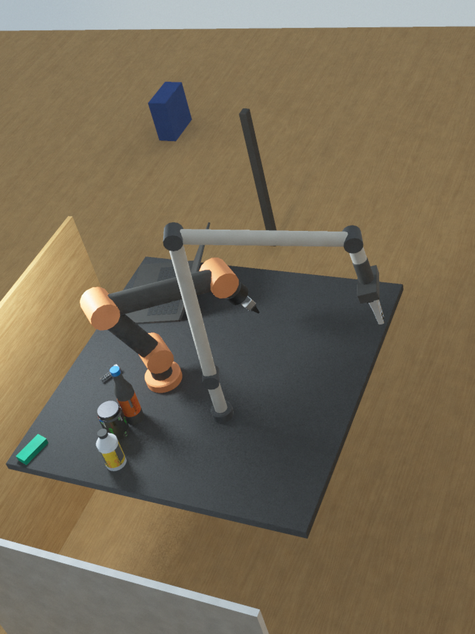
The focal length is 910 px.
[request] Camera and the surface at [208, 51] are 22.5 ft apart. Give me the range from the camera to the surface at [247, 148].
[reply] Roughly 15 ft.
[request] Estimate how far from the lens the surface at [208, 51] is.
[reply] 22.5 ft.
